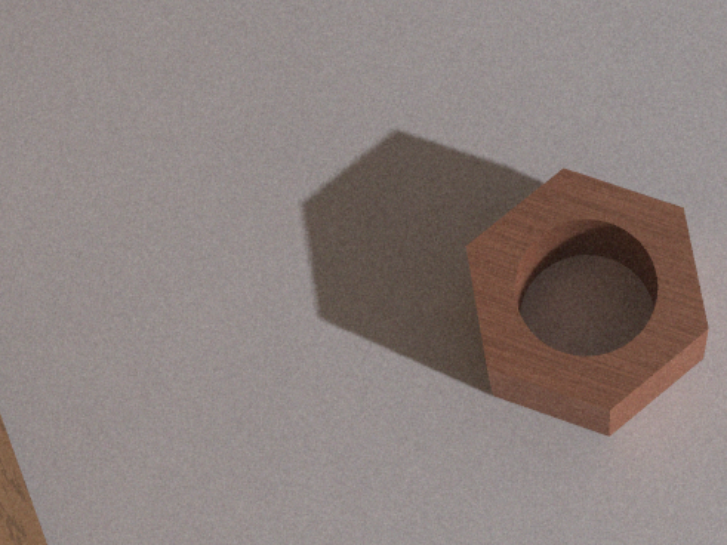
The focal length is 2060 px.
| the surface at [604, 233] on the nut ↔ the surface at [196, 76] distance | 7cm |
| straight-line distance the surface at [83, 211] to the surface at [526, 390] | 8cm |
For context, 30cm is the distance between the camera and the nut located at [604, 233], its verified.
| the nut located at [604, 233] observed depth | 30cm |
